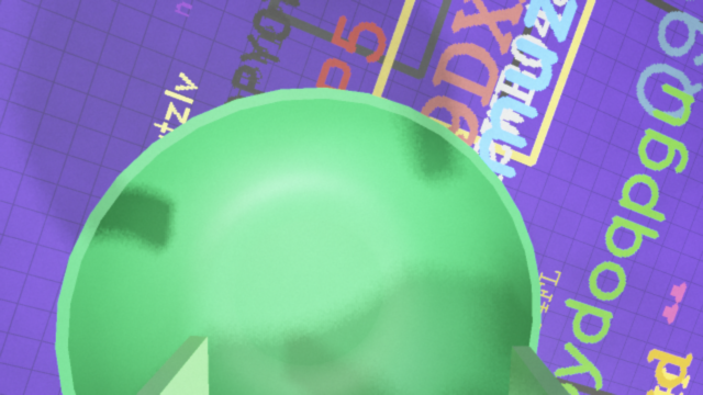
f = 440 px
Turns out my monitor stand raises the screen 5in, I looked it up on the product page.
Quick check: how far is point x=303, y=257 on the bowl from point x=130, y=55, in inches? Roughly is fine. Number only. 4
